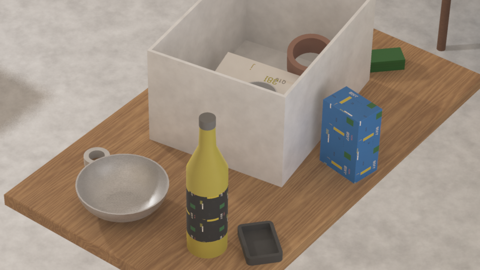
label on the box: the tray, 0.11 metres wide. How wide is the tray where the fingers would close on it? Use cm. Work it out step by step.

True size ≈ 11.0 cm (as stated)
There's nothing to calculate: the width is 11.0 cm.
